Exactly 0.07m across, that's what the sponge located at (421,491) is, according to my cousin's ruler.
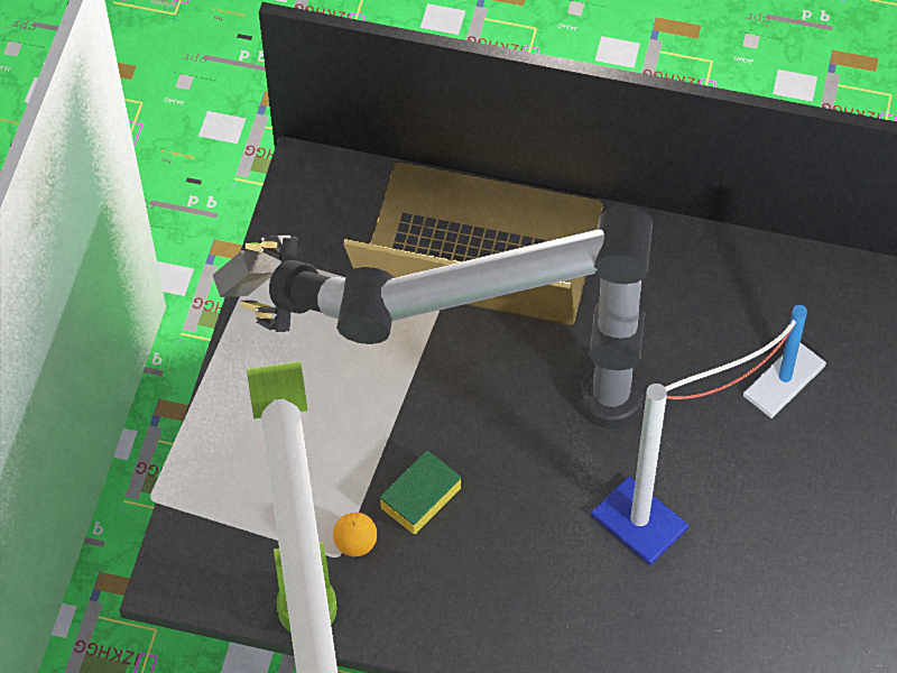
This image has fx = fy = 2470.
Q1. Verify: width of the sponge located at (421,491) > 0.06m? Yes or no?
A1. yes

